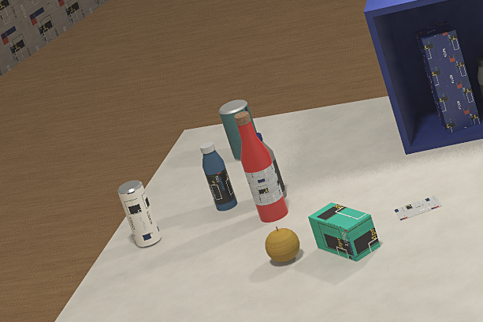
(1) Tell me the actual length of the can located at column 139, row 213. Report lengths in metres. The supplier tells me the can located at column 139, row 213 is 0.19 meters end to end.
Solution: 0.19 meters
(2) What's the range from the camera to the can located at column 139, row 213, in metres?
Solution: 4.69 meters
